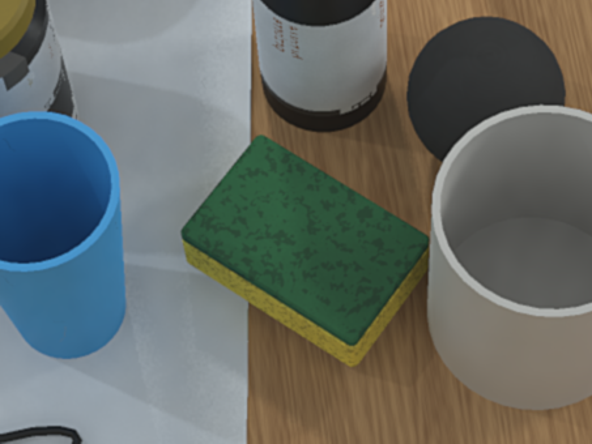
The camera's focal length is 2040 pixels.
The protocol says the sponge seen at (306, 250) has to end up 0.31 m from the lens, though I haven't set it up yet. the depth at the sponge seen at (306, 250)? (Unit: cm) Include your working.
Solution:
Real span ≈ 9.0 cm
Opposite edges: (214, 189), (399, 308)
Apparent span = √((399 − 214)² + (308 − 189)²) = 220 px
Distance = focal length × real span / apparent span = 2040 × 9.0 / 220 = 83.5 cm
